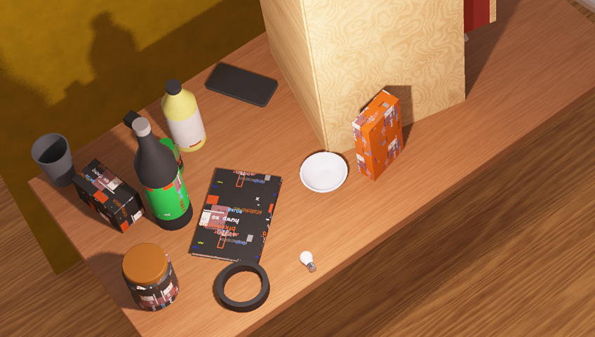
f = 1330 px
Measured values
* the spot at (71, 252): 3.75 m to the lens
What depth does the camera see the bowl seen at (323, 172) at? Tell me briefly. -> Depth: 2.81 m.
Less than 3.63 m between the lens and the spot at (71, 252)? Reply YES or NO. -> NO
